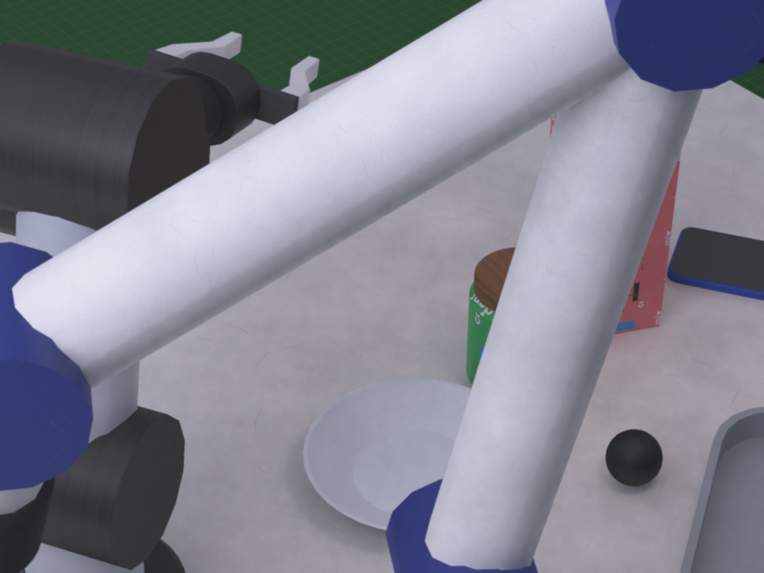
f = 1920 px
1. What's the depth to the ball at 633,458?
132 centimeters, roughly.
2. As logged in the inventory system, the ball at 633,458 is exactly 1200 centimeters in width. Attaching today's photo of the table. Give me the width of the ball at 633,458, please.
1200 centimeters can't be right. It looks like about 4 centimeters.
